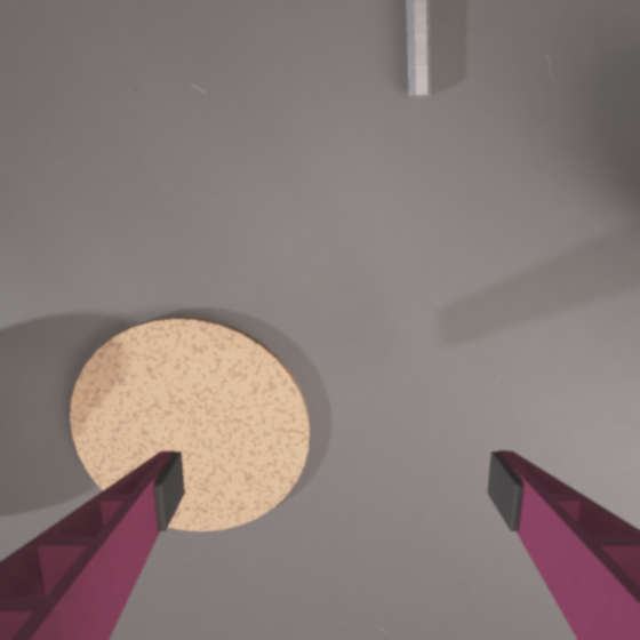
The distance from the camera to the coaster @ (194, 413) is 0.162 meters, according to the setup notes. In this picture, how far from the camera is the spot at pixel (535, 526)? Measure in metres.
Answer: The depth is 0.103 meters.
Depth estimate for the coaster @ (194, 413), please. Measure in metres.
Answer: Using the given value, 0.162 meters.
